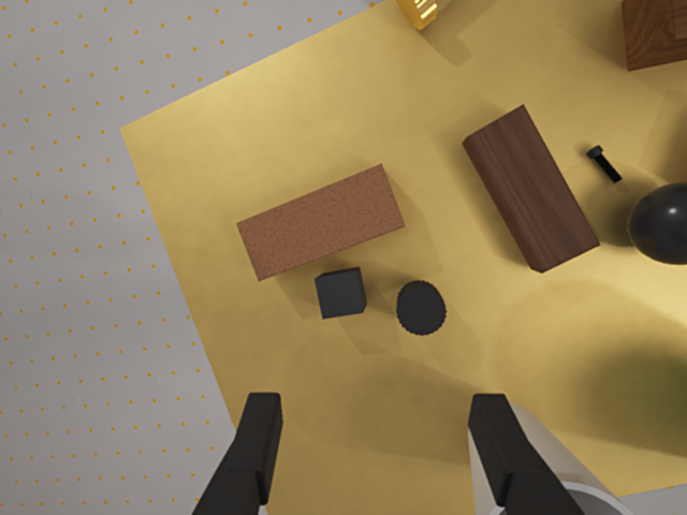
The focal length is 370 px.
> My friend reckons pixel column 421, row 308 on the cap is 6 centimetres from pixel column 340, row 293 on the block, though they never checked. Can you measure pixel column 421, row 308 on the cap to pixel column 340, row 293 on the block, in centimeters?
5 centimetres
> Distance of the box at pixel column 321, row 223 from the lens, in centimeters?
22 centimetres
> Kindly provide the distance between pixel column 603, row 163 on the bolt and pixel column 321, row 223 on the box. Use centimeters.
16 centimetres
